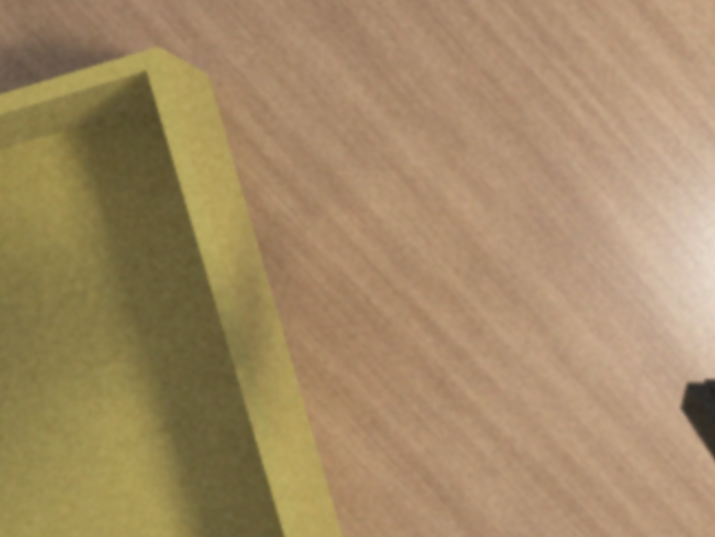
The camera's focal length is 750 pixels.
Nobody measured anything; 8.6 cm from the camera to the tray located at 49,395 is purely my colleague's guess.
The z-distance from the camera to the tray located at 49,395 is 18.8 cm.
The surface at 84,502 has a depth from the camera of 19.1 cm.
